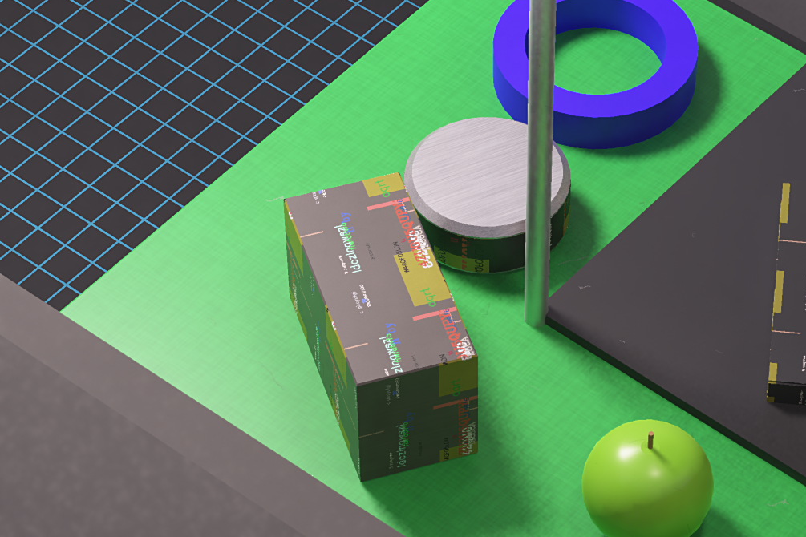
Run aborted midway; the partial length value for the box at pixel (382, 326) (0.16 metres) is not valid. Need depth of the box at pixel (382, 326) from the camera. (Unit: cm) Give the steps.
Actual size ~ 14.4 cm
Opposite edges: (330, 187), (435, 462)
Size in the image = sqrt((435 - 330)**2 + (462 - 187)**2) = 294 px
Focal length ~ 3180 px
Distance from the camera = focal length * actual size / size in the image = 3180 * 14.4 / 294 = 155.8 cm
